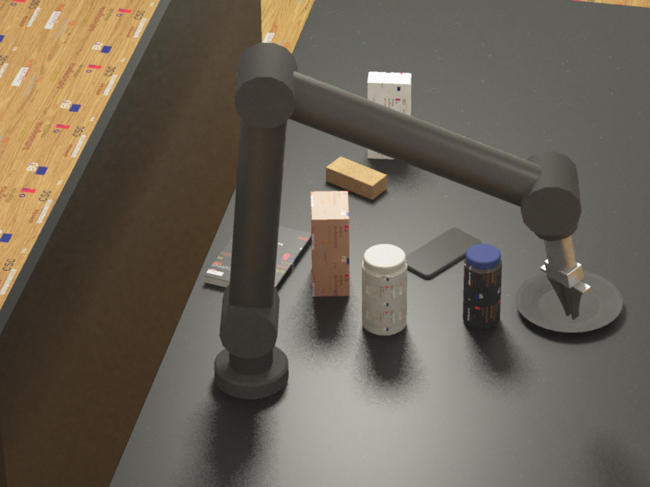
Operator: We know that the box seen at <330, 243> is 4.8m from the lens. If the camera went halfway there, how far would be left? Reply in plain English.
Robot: It works out to 2.4m.
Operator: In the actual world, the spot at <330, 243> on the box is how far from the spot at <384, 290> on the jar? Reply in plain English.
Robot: I get 0.15m.
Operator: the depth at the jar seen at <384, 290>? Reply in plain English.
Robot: 4.71m.
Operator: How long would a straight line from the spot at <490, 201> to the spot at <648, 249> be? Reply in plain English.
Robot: It comes to 0.32m.
